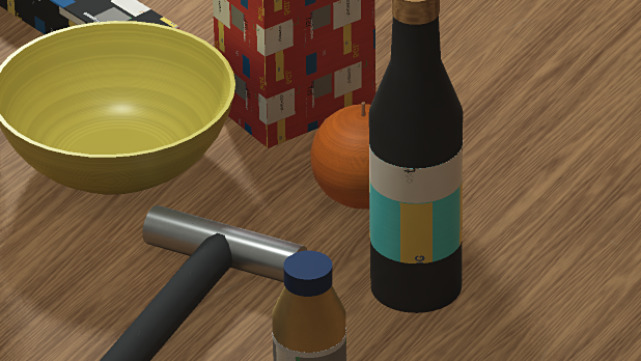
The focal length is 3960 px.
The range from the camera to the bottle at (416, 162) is 8.3 ft.
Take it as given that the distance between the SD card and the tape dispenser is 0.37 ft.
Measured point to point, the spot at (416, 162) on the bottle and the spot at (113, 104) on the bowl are 1.1 ft apart.
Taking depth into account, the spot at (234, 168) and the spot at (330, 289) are 1 ft apart.
